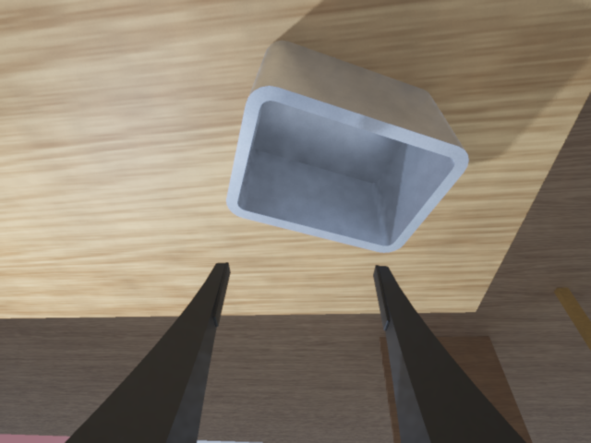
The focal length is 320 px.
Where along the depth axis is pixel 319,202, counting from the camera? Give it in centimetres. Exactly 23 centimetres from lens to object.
23 centimetres
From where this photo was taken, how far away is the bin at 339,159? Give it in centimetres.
approx. 25.5 centimetres
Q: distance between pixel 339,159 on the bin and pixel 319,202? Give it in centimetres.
approx. 4.7 centimetres
